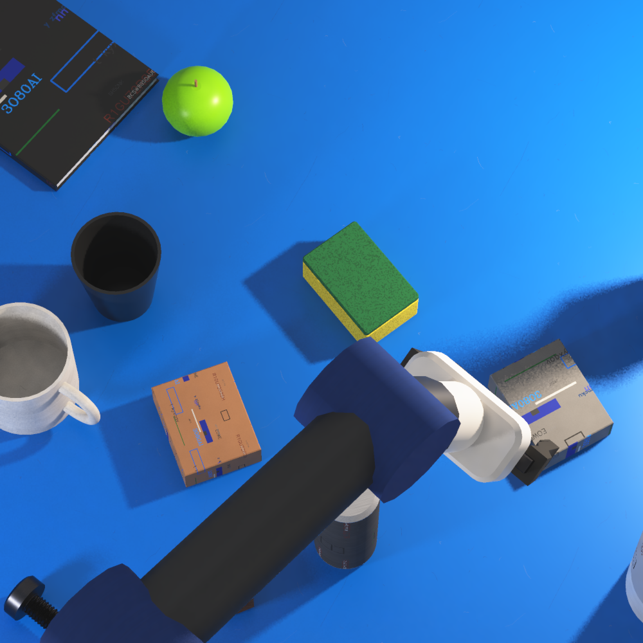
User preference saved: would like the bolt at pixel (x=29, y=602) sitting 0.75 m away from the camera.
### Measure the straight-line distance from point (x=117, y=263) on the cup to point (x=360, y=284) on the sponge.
0.22 m.

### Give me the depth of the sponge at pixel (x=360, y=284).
2.26 m.

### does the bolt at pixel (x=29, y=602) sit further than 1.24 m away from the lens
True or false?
True.

